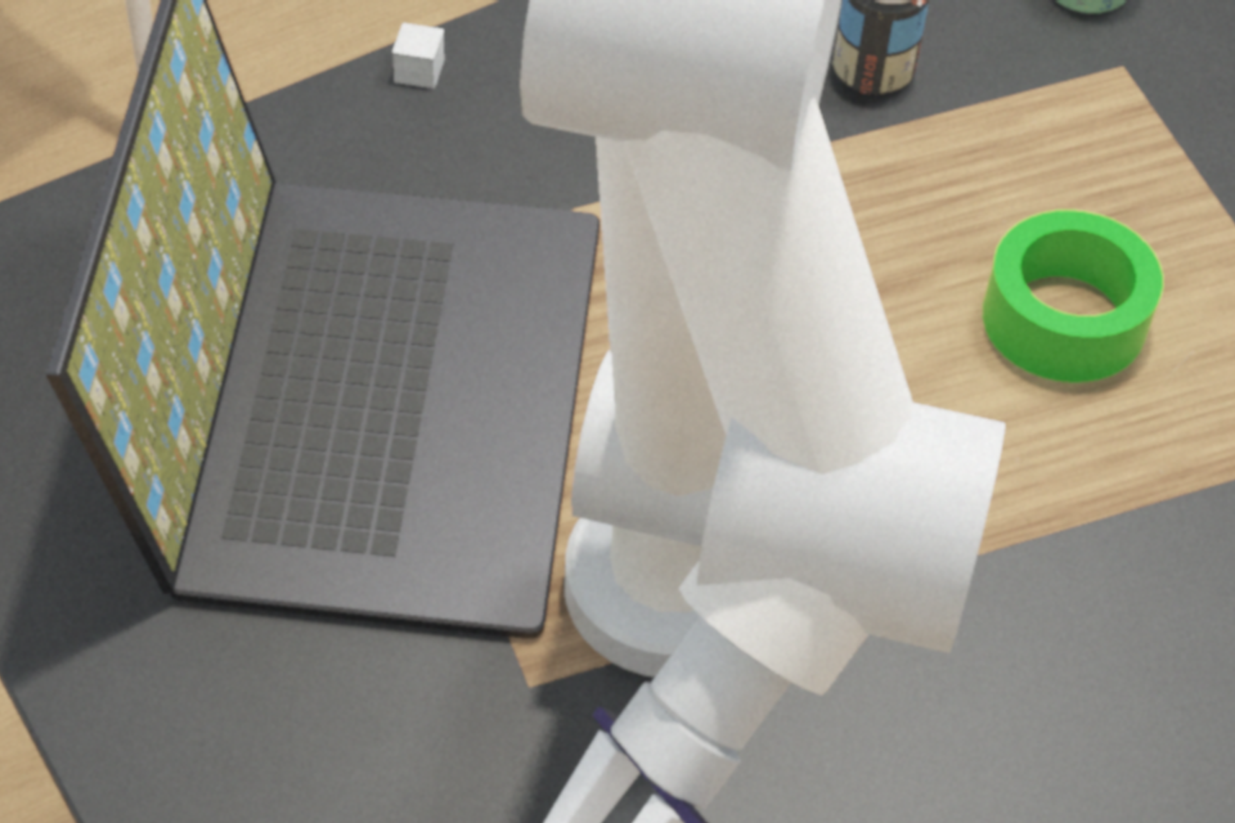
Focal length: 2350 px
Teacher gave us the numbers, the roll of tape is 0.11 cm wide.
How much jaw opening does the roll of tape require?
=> 0.11 cm can't be right. It looks like about 0.11 m.
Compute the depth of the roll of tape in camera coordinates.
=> About 1.59 m.
